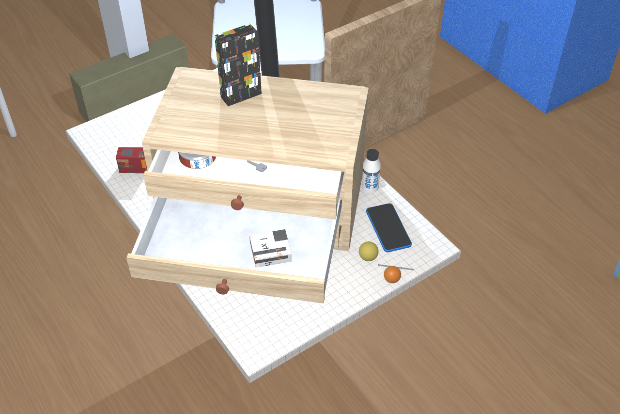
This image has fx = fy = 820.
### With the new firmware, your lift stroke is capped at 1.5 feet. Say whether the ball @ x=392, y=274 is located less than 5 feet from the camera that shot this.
No

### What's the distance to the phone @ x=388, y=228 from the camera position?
7 feet

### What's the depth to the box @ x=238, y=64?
6 feet

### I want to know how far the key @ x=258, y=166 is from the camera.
6 feet

